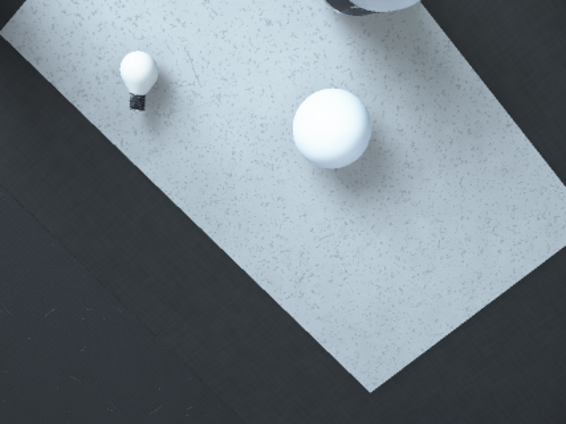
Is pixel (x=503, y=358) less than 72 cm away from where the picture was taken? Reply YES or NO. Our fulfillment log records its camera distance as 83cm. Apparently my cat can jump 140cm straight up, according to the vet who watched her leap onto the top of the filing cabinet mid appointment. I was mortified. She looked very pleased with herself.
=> NO.
